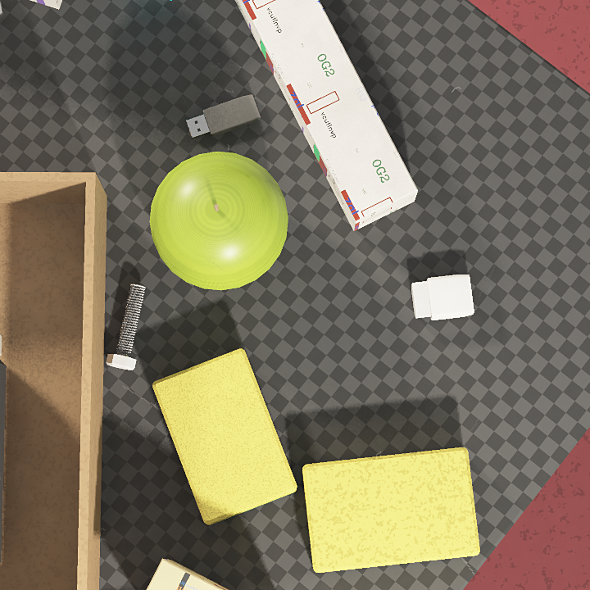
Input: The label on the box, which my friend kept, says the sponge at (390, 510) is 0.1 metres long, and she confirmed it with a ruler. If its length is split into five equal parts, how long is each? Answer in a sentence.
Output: Going by the figure you gave, it's 0.02 metres.
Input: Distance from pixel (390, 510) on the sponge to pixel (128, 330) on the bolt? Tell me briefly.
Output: Straight line: 0.19 metres.
